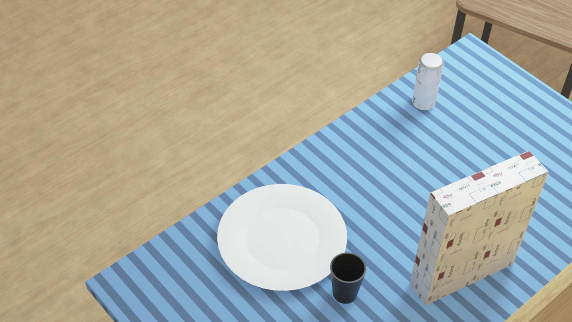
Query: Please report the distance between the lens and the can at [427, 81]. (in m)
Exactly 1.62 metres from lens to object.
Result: 1.62 metres.
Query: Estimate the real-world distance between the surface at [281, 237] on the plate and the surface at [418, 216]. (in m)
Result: Approx. 0.24 metres.
